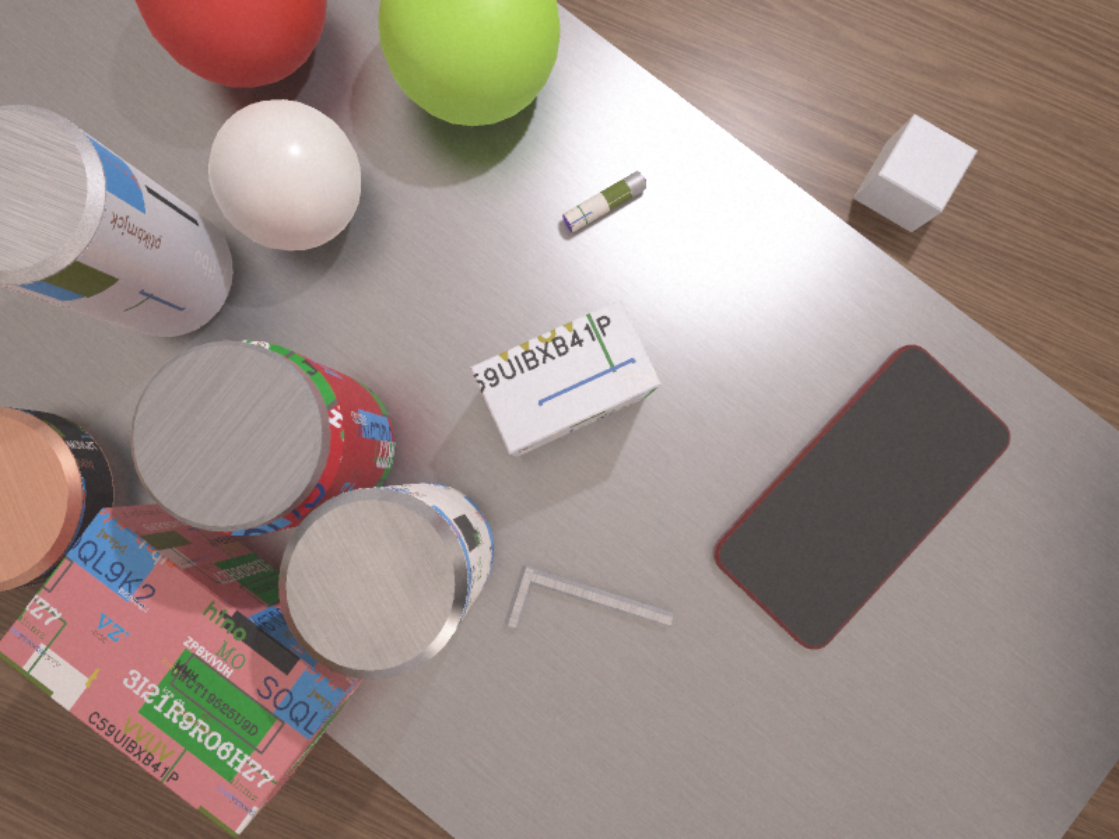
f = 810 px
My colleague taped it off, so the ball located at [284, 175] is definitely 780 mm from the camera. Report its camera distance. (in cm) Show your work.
Distance from the camera = 78.0 cm (your figure)
There's nothing to calculate: the depth is 78.0 cm.
